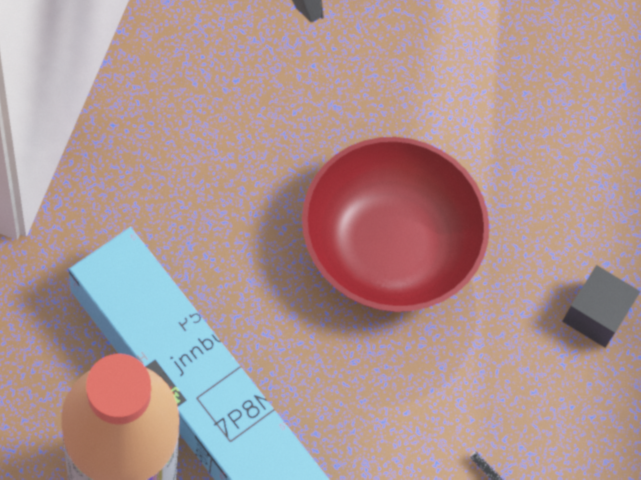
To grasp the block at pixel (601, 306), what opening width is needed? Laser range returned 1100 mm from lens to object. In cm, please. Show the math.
Distance ≈ 110.0 cm (from the question)
Opposite edges: (579, 293), (623, 319)
Span in the image = sqrt((623 - 579)^2 + (319 - 293)^2) = 51 px
Focal length ≈ 2090 px
True span = distance * span in the image / focal length = 110.0 * 51 / 2090 = 2.7 cm
